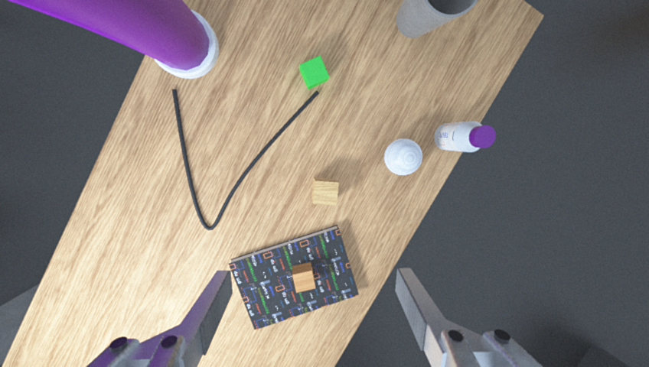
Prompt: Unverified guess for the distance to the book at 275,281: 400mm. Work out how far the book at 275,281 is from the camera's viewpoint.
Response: approximately 461mm

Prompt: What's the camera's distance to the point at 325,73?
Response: approximately 401mm

